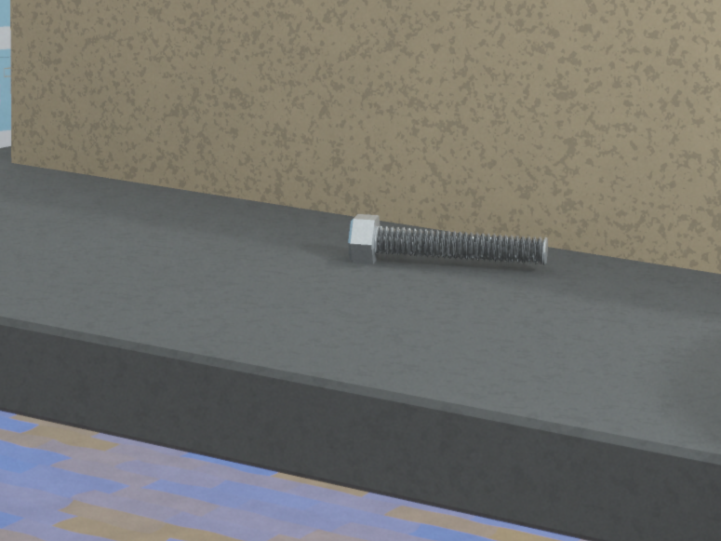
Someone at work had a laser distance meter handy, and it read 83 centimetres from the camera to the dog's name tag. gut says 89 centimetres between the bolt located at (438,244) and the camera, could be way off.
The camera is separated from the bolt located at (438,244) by 69.1 centimetres.
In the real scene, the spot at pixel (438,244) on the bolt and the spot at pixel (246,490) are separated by 211.5 centimetres, point to point.
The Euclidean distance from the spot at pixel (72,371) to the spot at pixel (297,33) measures 22.6 centimetres.
